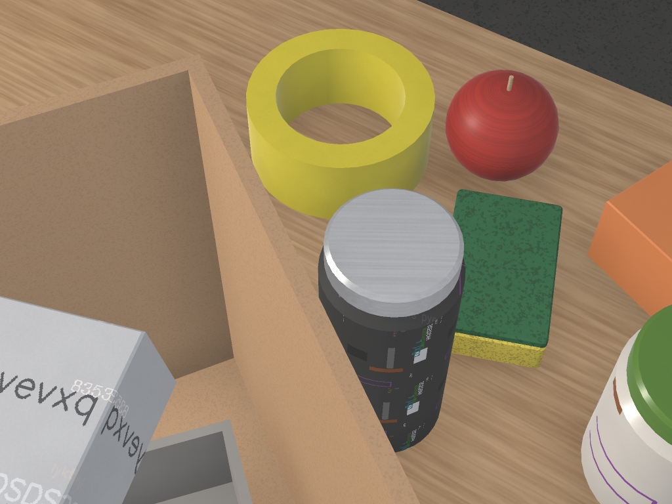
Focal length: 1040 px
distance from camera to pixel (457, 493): 52.1cm
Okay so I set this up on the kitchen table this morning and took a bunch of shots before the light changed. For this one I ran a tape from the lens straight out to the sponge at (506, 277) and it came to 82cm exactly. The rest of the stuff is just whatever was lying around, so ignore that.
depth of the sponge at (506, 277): 82cm
